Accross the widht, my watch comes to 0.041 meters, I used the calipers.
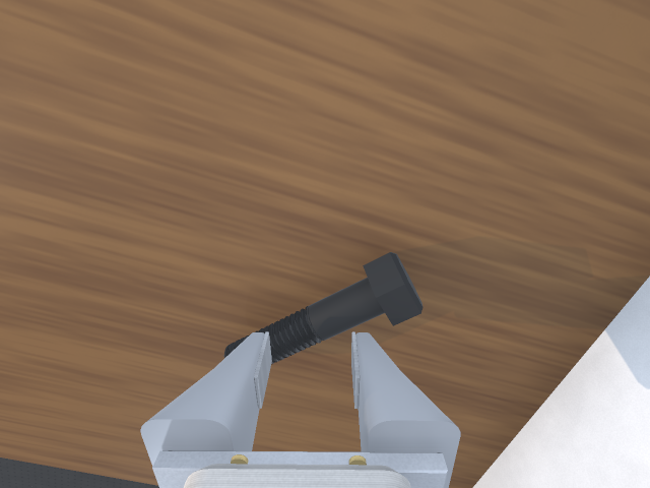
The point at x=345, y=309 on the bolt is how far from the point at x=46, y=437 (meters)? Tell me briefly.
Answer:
I get 0.241 meters.
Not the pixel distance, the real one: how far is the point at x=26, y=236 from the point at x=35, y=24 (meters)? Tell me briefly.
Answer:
Straight line: 0.098 meters.
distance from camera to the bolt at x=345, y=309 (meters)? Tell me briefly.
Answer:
Maybe 0.162 meters.
